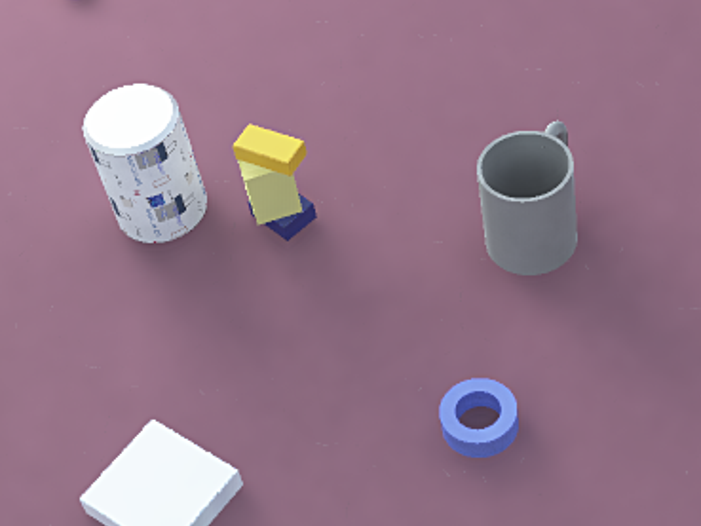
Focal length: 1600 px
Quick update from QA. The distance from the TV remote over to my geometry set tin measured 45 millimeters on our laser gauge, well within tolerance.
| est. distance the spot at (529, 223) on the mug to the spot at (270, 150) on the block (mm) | 201 |
